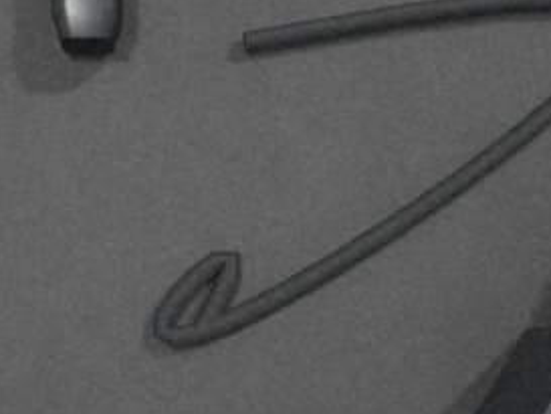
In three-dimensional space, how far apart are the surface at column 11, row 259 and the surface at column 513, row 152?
around 4.4 inches
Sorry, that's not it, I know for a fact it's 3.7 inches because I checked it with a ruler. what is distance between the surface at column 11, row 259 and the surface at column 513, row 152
3.7 inches
